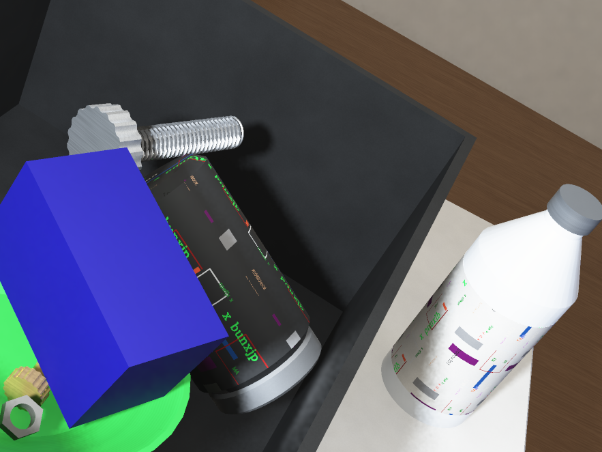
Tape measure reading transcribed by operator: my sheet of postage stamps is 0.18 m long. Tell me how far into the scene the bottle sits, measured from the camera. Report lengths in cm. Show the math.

Real span ~ 18.8 cm
Endpoints: (400, 407), (593, 196)
Span in pixels = sqrt((593 - 400)**2 + (407 - 196)**2) = 286 px
Focal length ~ 1010 px
Distance = focal length * real span / span in pixels = 1010 * 18.8 / 286 = 66.4 cm
